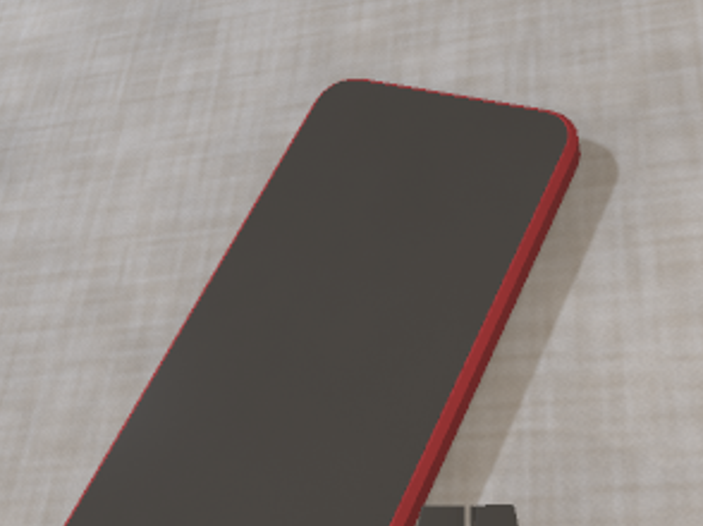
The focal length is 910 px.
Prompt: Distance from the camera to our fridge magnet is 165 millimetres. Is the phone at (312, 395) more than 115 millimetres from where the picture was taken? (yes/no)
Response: yes

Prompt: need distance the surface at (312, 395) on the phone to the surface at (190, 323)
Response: It comes to 36 millimetres.

